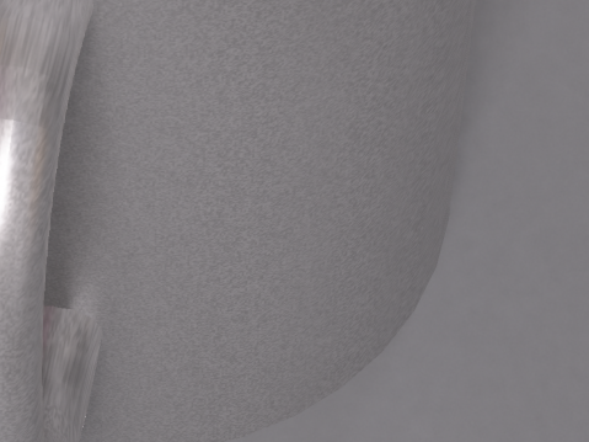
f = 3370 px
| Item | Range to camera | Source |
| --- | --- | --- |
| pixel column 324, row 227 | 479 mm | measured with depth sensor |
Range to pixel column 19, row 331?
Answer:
411 mm
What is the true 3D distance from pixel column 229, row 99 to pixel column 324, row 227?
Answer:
42 mm
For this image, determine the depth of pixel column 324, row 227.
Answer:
479 mm
